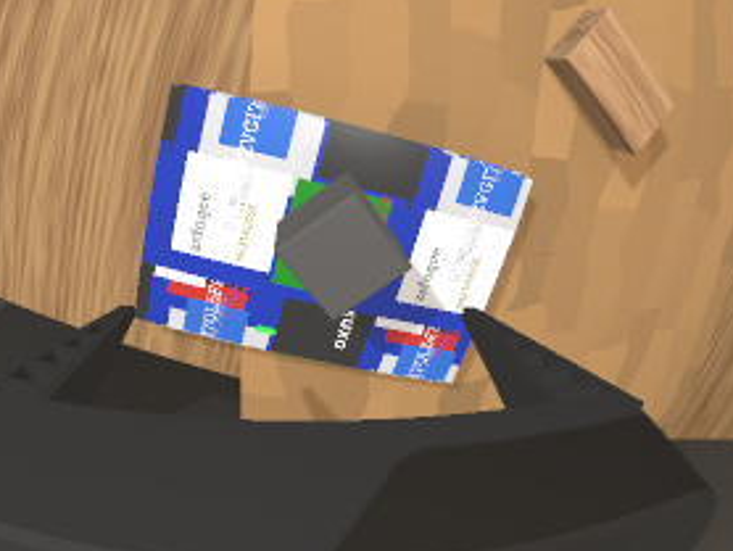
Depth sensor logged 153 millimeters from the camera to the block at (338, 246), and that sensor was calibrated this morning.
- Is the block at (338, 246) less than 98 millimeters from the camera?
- No.
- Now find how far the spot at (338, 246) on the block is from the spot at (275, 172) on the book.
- Around 43 millimeters.
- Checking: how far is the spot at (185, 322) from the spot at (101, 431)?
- Around 144 millimeters.
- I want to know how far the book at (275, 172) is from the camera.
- Around 173 millimeters.
